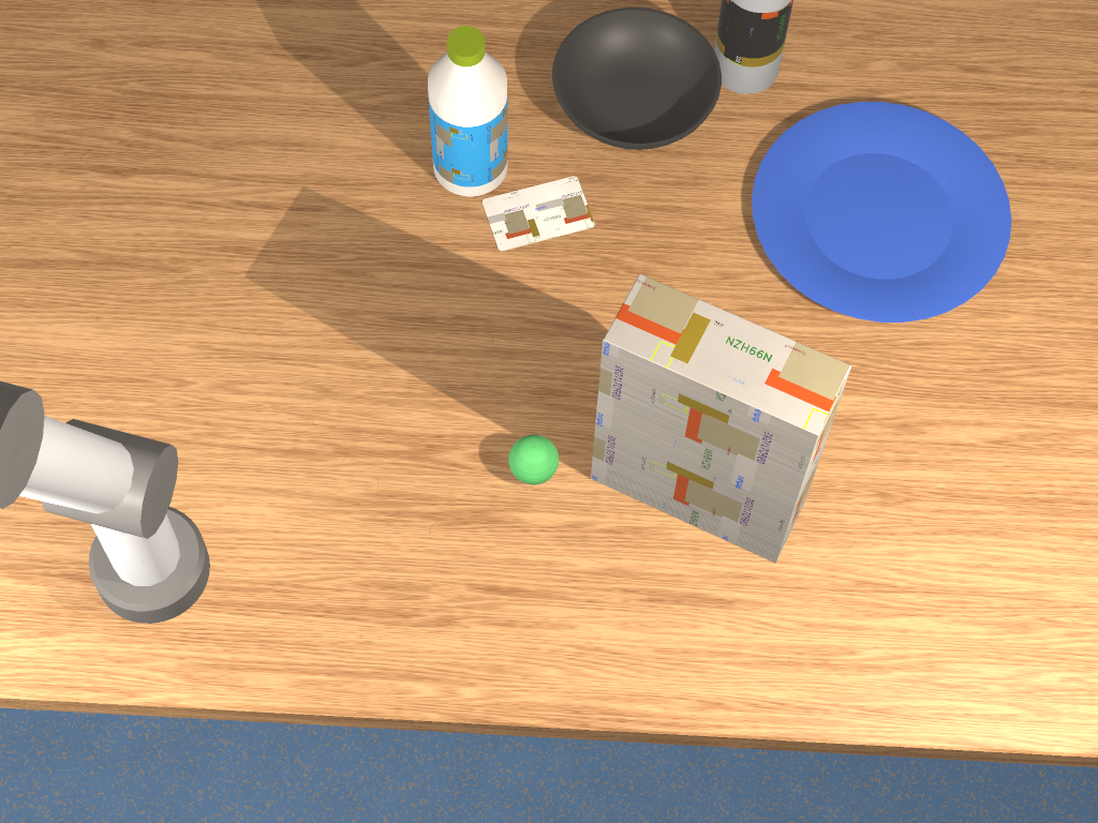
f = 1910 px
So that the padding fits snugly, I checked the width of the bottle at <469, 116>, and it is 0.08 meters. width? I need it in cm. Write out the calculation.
Actual size = 8.0 cm (given)
Answer: 8.0 cm
